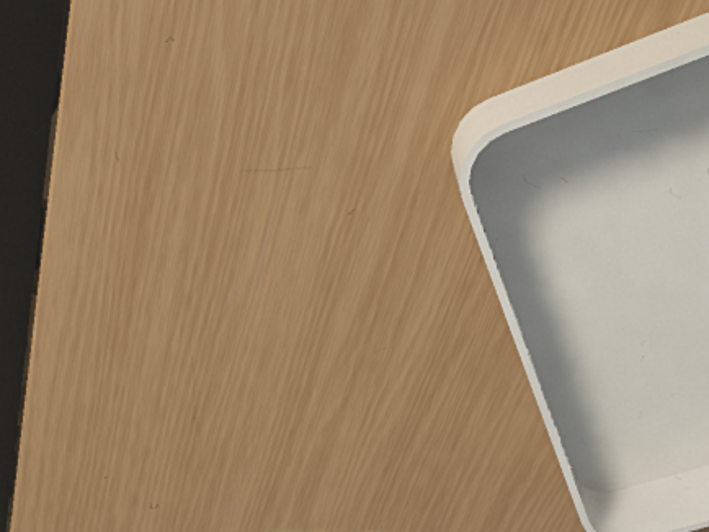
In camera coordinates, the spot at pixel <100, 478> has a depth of 35.9 cm.
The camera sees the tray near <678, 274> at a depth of 30.8 cm.
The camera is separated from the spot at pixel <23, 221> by 120.8 cm.
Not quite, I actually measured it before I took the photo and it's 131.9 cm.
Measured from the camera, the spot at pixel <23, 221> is 131.9 cm away.
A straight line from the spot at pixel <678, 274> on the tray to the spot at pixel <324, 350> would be 15.1 cm long.
